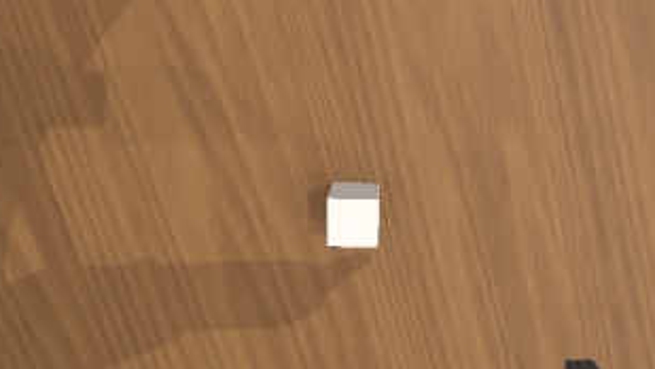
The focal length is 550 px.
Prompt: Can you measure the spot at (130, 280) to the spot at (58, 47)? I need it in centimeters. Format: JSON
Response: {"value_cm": 13}

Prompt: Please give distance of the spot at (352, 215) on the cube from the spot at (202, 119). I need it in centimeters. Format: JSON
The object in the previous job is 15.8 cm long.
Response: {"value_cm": 9.3}

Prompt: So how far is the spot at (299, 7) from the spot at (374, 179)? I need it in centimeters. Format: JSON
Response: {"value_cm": 9.6}

